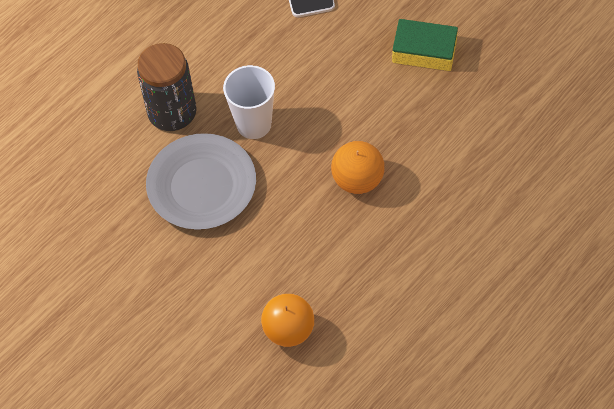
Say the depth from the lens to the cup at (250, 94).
About 2.23 m
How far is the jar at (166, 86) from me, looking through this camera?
About 2.15 m
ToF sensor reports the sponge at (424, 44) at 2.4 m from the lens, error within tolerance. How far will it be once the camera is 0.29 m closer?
2.11 m
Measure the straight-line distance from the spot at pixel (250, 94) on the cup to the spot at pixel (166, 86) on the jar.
About 0.15 m
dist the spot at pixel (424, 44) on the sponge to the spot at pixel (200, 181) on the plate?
About 0.43 m
